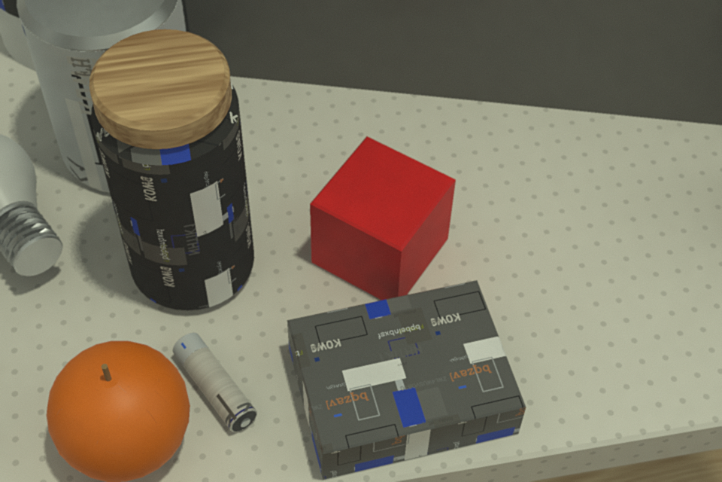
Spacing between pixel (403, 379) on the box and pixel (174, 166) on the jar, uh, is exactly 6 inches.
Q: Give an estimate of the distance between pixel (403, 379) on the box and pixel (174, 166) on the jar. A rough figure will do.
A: 6 inches.
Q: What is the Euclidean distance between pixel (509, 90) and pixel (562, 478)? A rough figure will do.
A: 36 inches.
